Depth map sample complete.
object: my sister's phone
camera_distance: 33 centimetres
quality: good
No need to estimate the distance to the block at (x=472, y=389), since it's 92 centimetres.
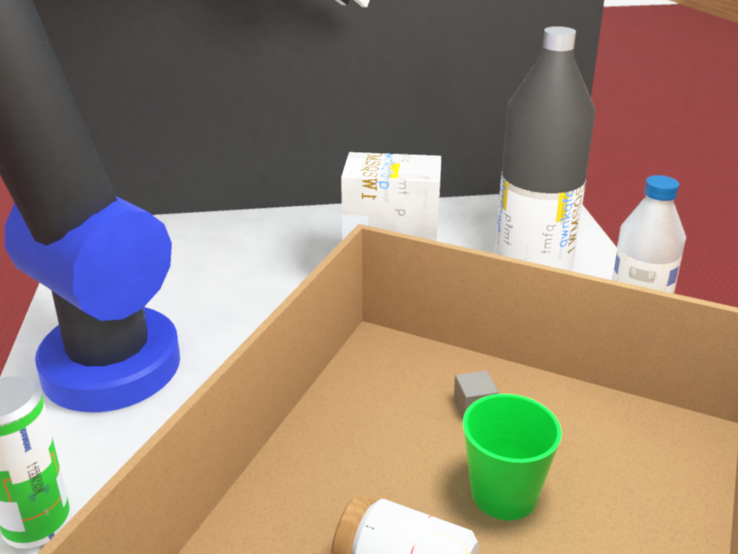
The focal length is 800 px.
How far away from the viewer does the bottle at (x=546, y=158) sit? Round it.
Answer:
100 centimetres from the camera.
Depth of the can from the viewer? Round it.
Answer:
The camera is 73 centimetres from the can.
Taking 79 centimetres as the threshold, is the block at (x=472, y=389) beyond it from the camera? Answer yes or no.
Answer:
Yes
